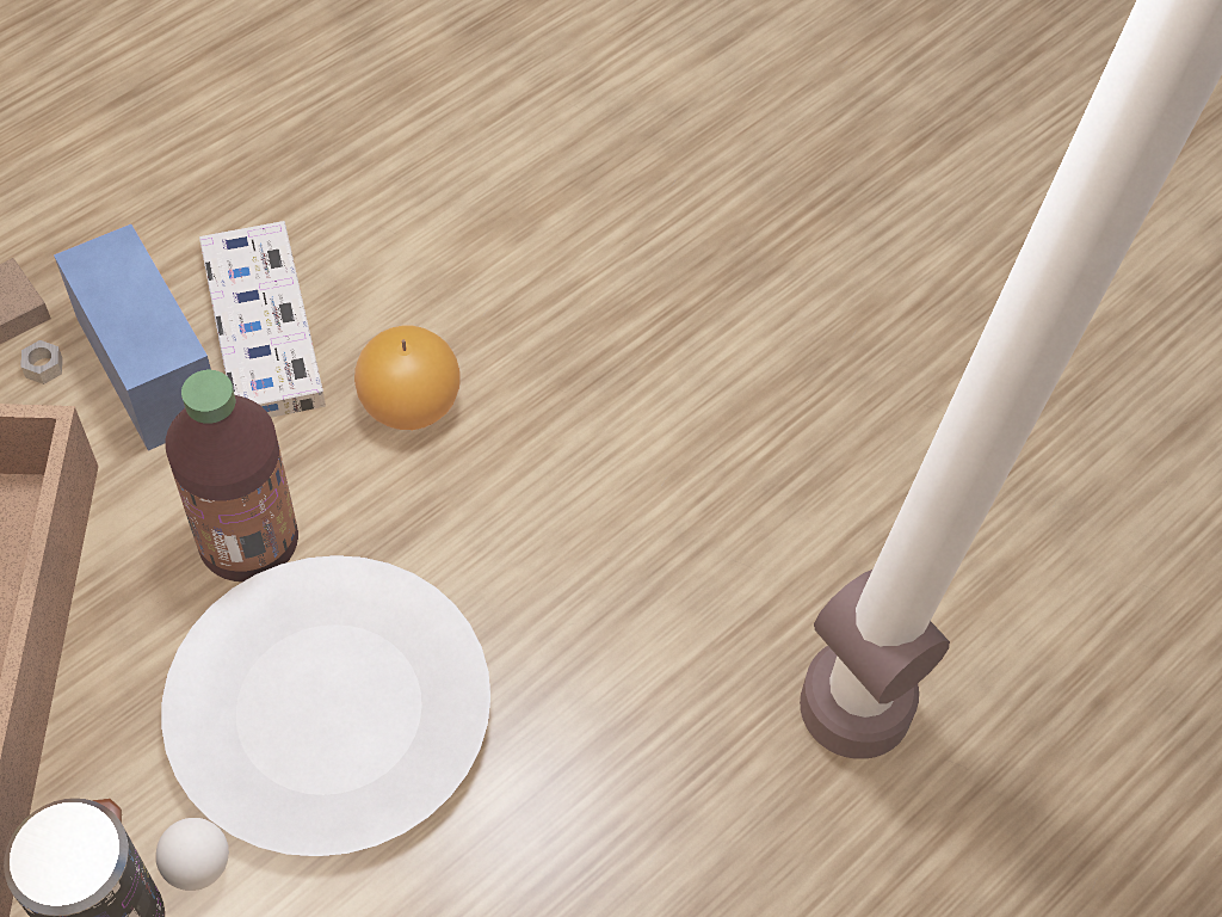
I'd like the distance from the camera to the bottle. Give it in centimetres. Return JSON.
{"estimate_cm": 108.8}
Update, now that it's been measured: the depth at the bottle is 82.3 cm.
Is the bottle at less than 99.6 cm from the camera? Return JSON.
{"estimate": true}
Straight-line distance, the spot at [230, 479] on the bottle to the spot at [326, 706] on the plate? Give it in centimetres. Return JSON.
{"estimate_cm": 12.4}
